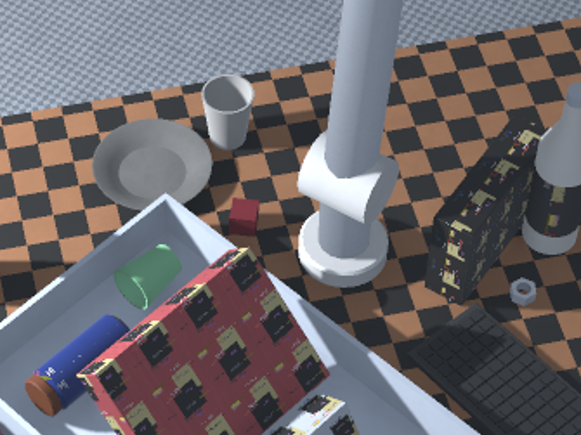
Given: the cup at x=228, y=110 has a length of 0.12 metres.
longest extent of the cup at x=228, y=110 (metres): 0.12
